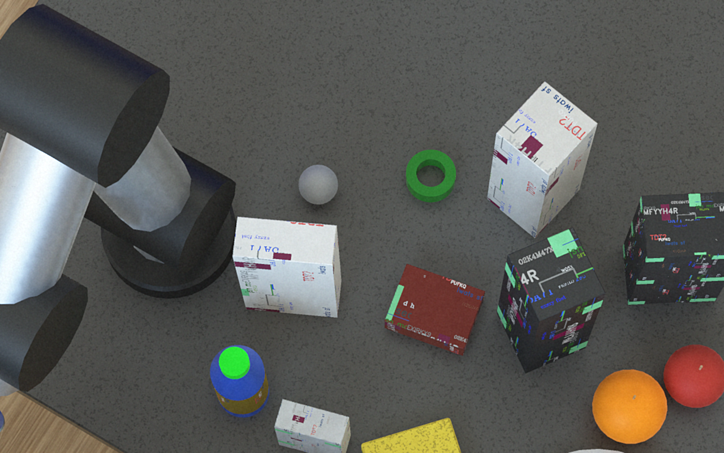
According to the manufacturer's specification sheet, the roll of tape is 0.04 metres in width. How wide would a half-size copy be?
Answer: 0.02 metres.
